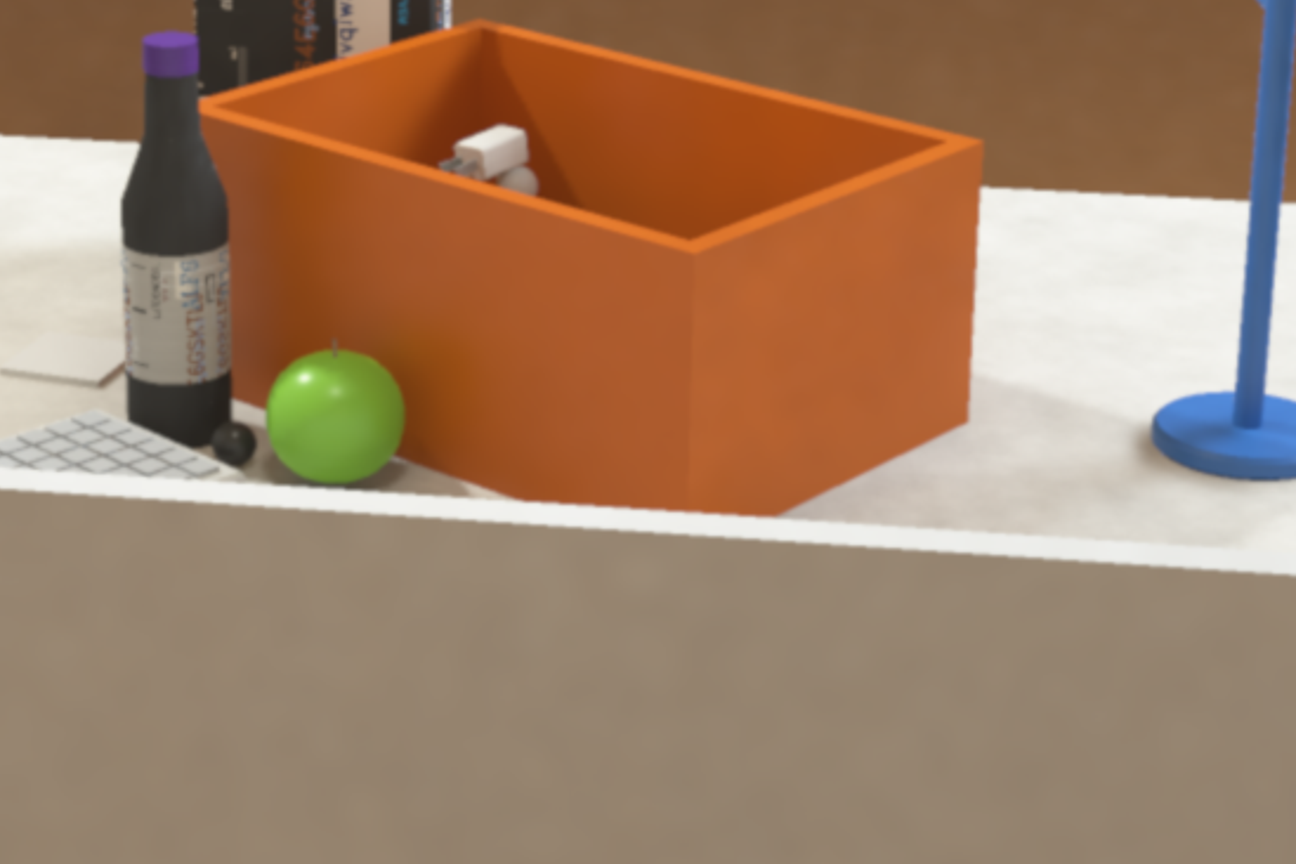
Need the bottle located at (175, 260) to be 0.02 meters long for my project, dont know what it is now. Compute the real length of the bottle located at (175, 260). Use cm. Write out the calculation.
Depth ~ 189.5 cm
Endpoints: (169, 33), (180, 444)
Apparent size = sqrt((180 - 169)**2 + (444 - 33)**2) = 411 px
Focal length ~ 3430 px
Real size = depth * apparent size / focal length = 189.5 * 411 / 3430 = 22.7 cm
